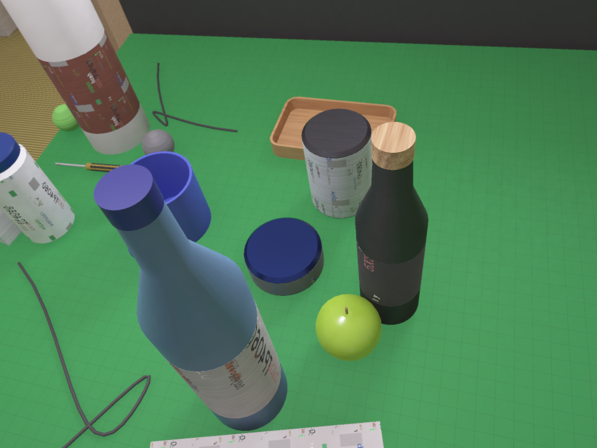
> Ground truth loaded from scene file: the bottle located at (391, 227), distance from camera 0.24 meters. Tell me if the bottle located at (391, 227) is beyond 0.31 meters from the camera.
no
